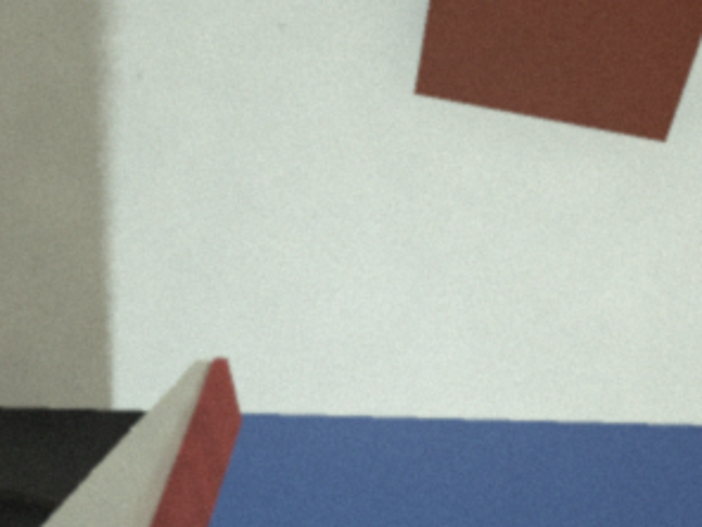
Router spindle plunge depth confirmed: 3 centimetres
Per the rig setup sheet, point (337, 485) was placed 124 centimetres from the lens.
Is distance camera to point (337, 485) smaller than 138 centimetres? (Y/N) Y.
